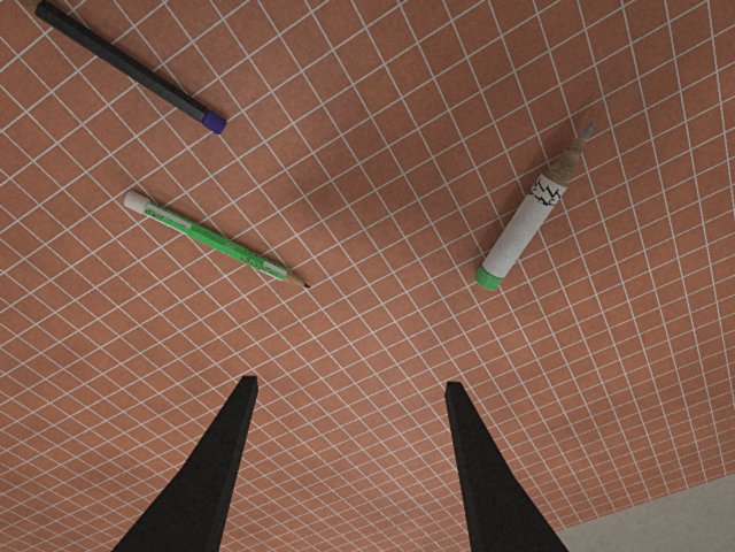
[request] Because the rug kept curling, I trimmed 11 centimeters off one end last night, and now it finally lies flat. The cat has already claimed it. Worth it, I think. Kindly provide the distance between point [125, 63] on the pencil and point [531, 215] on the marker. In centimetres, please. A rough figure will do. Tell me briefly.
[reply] Straight line: 18 centimeters.
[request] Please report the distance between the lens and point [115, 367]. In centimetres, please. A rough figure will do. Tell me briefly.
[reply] Its depth is about 27 centimeters.
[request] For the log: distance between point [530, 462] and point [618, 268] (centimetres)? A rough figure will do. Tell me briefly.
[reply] 18 centimeters or so.
